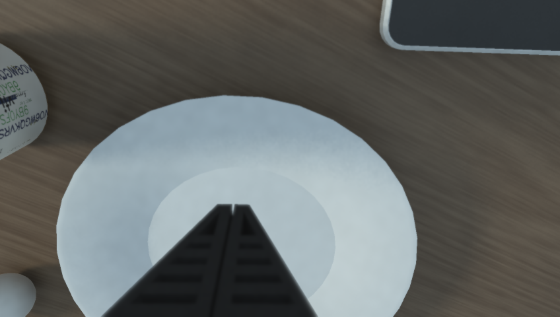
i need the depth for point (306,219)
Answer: Around 19 cm.
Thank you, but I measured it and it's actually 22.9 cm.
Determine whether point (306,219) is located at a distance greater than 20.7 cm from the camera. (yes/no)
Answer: yes
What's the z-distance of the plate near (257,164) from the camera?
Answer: 21.1 cm from the camera.
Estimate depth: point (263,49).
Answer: Depth: 19.1 cm.
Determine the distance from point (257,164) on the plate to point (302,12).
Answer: 8.9 cm
